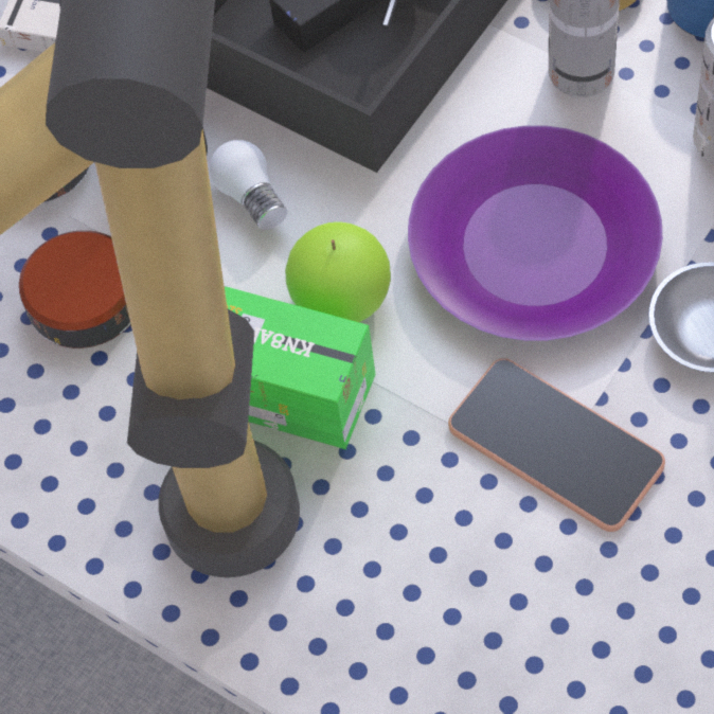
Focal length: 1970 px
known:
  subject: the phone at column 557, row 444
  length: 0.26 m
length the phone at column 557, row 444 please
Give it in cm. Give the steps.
Actual size = 26.0 cm (your figure)
No estimate is needed, so the answer is 26.0 cm.
